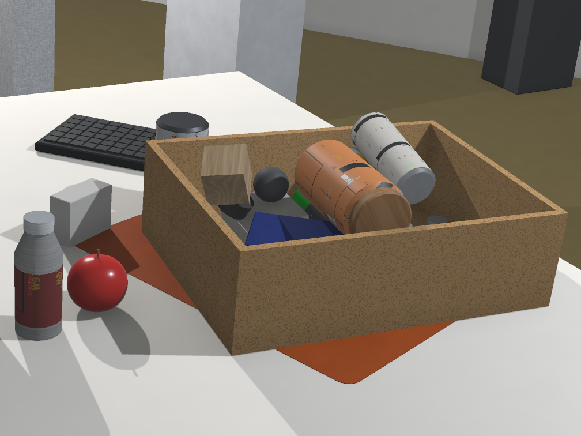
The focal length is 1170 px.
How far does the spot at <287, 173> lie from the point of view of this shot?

Estimated at 1490mm.

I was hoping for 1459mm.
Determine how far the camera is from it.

Close to 1490mm.

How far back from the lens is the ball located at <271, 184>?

It's about 1382mm away.

